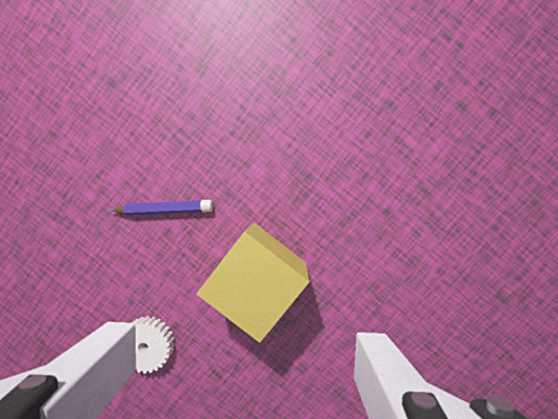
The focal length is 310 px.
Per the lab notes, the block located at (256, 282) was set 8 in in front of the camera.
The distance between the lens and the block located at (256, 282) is 8 in.
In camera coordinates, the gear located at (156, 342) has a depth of 10 in.
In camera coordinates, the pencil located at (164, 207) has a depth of 10 in.
